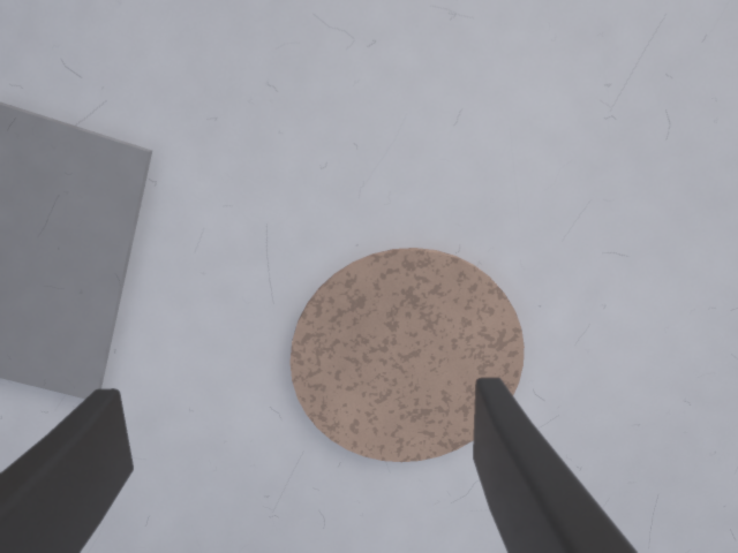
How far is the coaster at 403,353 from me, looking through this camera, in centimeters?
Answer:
Approx. 21.3 cm
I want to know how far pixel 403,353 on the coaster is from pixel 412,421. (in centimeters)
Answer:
Approx. 3.1 cm
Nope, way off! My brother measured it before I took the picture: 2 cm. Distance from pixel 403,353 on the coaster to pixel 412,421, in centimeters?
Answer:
2 cm
